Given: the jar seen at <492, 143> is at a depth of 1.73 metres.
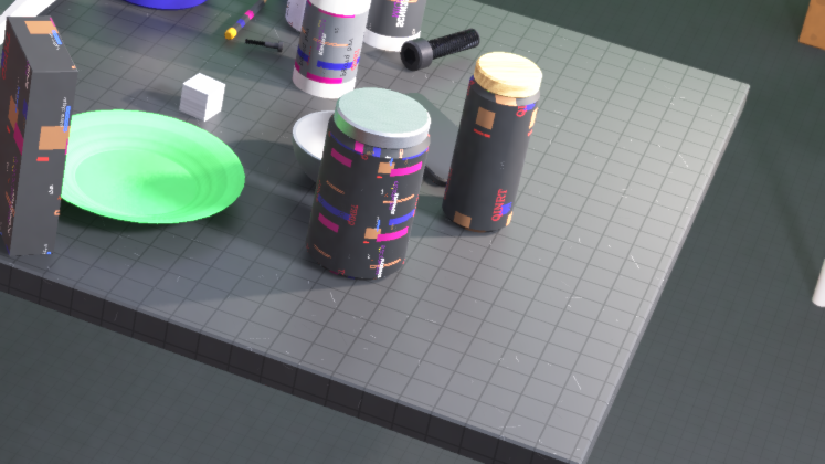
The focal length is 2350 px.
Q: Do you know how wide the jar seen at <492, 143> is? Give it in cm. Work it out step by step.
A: Distance: about 173.0 cm (as stated)
Opposite edges: (457, 134), (526, 150)
Size in pixels = sqrt((526 - 457)^2 + (150 - 134)^2) = 71 px
Physical size = distance * size in pixels / focal length = 173.0 * 71 / 2350 = 5.2 cm
